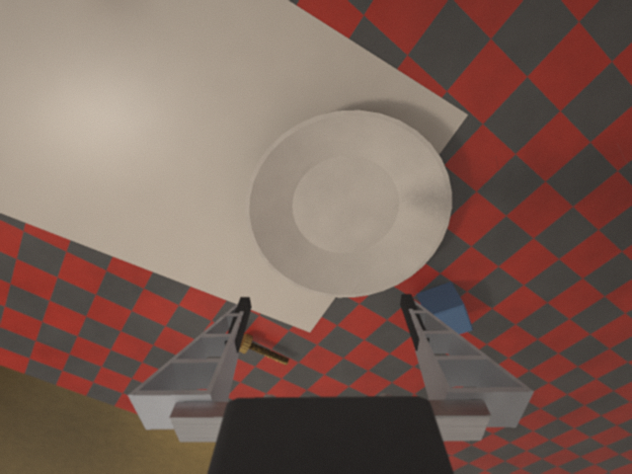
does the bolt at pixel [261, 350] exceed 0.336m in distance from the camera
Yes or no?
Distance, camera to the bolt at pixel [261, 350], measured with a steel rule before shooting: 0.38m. yes
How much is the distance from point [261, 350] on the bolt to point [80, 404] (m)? Going straight from point [261, 350] on the bolt to point [80, 404] covers 2.879m.
